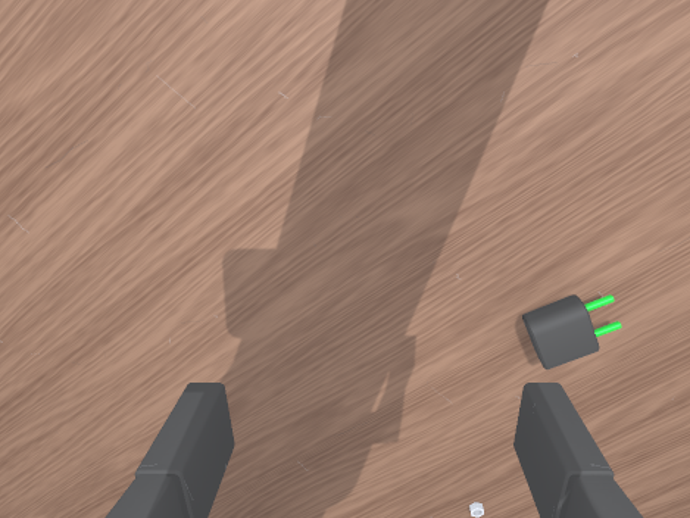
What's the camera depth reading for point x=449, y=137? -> Around 21.5 centimetres.
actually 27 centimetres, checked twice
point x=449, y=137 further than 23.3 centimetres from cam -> yes
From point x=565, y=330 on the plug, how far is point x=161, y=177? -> I get 28.1 centimetres.
